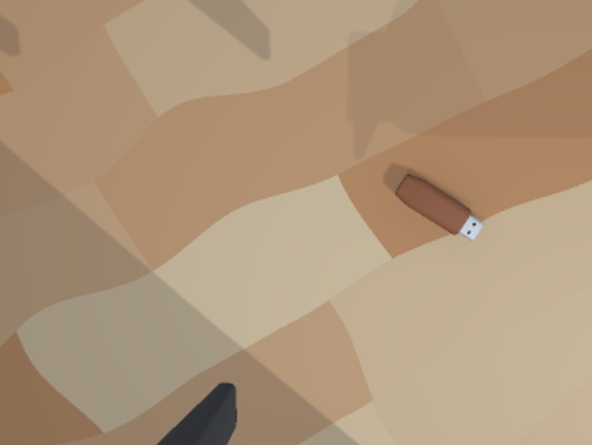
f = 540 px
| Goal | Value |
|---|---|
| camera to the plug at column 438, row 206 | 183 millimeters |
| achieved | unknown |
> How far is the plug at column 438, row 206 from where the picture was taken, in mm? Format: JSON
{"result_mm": 193}
